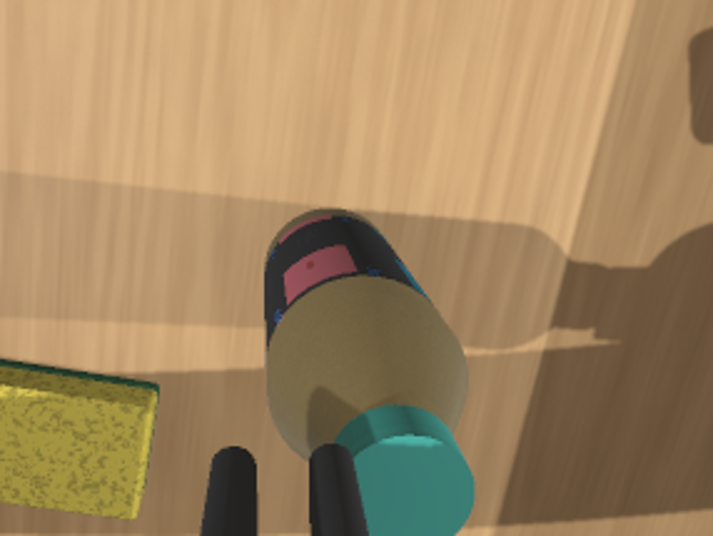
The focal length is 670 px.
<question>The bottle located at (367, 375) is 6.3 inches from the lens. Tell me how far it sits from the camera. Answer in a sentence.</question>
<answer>Along the camera's viewing axis, the bottle located at (367, 375) is 6.3 inches out.</answer>
